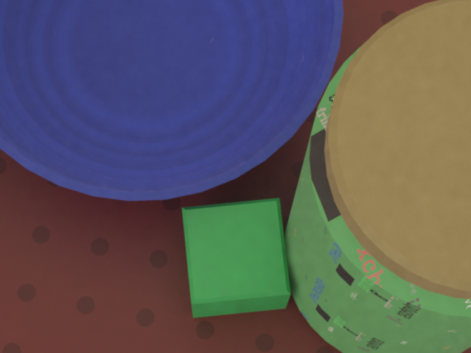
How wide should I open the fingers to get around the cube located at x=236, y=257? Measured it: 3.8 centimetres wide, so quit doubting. 3.8 centimetres
